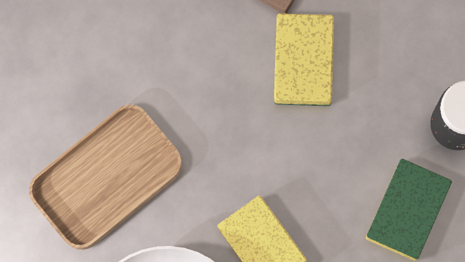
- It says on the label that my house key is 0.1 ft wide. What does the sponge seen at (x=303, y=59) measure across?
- 0.2 ft
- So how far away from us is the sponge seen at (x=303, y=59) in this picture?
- 5.5 ft
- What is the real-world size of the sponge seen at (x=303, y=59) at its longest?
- 0.4 ft
